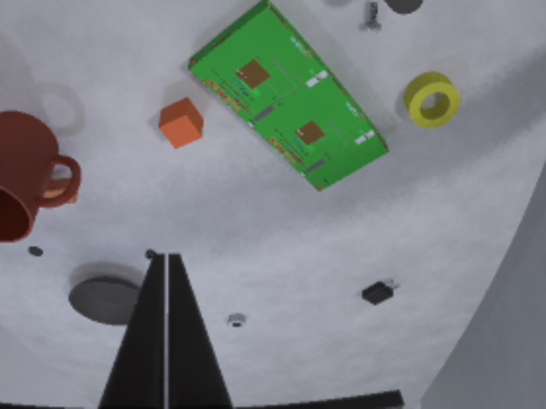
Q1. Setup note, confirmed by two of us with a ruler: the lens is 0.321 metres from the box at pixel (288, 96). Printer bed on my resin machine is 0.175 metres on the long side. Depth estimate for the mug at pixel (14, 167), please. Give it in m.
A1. About 0.289 metres

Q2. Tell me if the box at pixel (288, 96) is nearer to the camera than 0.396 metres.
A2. Yes

